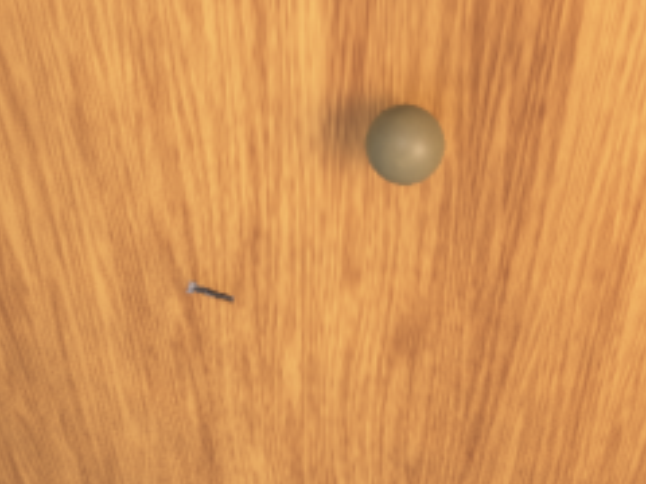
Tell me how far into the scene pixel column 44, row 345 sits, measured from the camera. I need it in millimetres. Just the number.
676
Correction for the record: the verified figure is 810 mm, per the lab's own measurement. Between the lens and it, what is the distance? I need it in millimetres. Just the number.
810
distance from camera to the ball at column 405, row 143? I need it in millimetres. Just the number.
539
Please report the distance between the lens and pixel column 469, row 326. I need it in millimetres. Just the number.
671
